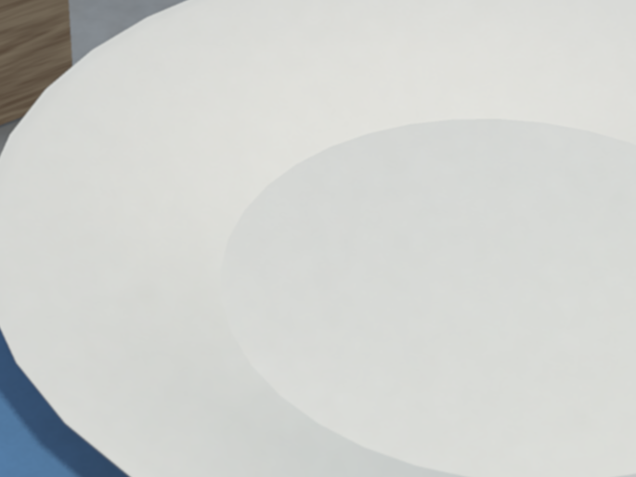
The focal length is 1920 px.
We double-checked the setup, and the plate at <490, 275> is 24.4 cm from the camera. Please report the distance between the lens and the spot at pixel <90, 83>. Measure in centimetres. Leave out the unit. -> 25.8
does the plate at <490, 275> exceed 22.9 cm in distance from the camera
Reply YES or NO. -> YES
